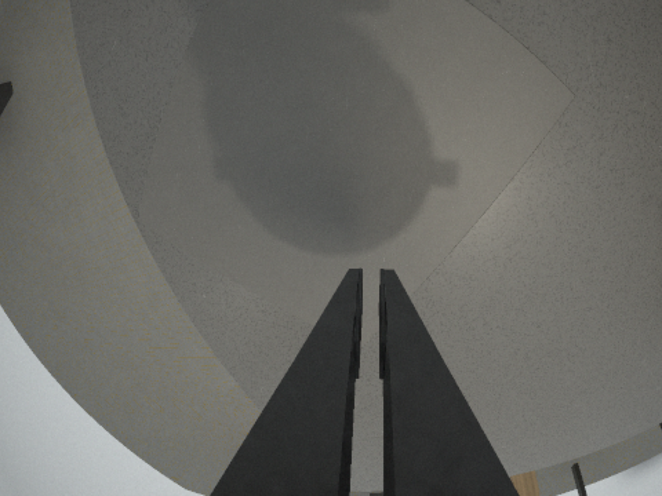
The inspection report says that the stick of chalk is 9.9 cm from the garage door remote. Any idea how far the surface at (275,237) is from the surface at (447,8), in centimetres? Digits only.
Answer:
12.6
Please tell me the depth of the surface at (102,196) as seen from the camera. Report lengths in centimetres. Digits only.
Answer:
109.3
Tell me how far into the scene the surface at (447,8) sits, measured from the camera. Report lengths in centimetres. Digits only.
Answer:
8.8
